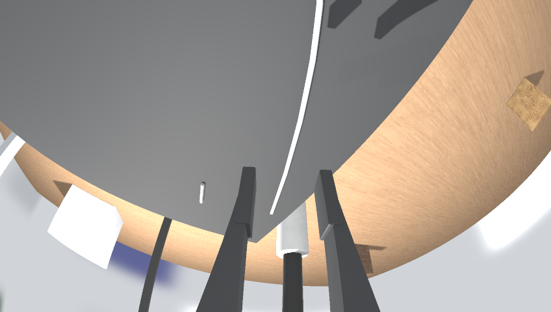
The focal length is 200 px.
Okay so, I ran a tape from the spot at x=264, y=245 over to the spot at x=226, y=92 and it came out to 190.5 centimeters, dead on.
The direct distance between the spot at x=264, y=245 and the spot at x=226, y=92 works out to 190.5 centimeters.
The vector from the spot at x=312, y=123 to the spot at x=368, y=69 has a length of 7.7 centimeters.
